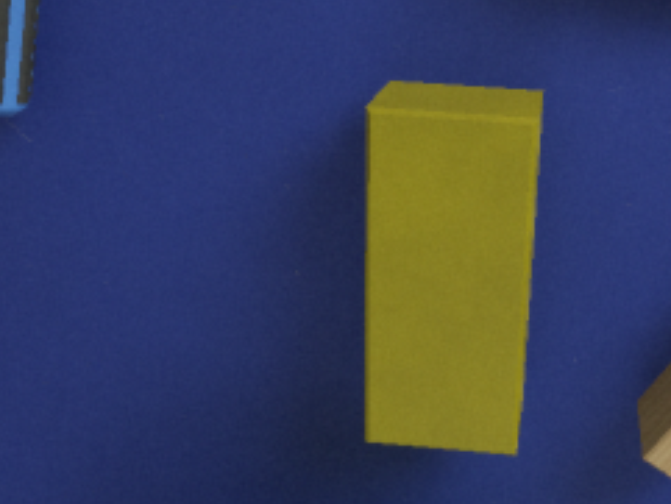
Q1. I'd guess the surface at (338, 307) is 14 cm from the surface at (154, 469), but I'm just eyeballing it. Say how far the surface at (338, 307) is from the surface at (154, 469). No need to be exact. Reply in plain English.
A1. Looks like 10 cm.

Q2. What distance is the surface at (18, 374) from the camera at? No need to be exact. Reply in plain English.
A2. Roughly 39 cm from the viewpoint.

